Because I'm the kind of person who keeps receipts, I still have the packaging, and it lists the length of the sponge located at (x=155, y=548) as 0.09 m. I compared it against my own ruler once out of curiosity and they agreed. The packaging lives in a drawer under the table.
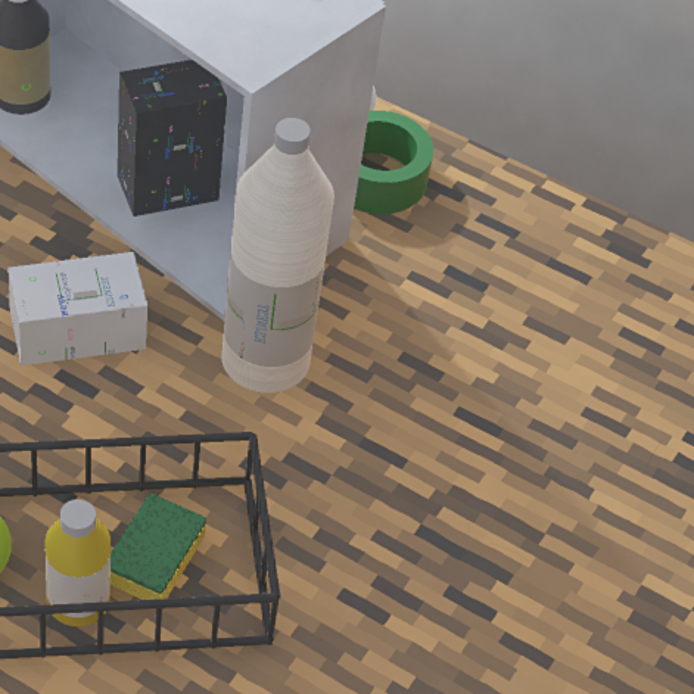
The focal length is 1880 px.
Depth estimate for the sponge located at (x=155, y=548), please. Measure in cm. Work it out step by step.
True span ≈ 9.0 cm (given)
Edges: (128, 592), (181, 506)
Span in pixels = √((181 - 128)² + (592 - 506)²) = 101 px
Distance = focal length × true span / span in pixels = 1880 × 9.0 / 101 = 167.5 cm
